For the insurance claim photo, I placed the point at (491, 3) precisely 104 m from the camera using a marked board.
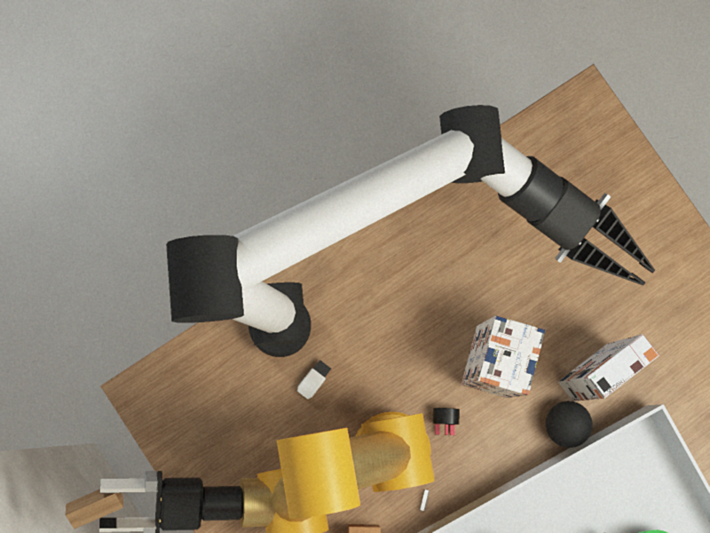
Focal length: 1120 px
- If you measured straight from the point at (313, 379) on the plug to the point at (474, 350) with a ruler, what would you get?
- 9.2 inches
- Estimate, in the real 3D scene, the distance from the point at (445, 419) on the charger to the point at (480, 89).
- 47.6 inches
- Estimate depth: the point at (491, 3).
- I think there's been a mix-up: it looks like 104 inches, not 104 m.
